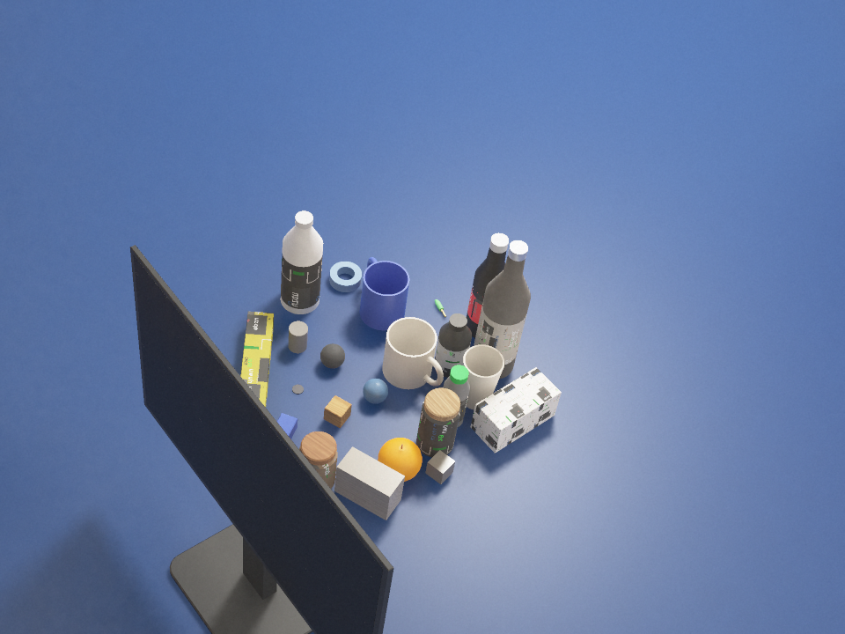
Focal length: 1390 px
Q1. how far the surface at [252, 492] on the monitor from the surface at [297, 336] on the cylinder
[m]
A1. 0.54 meters.

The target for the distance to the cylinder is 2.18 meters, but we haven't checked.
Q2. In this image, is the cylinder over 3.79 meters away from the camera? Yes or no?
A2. No.

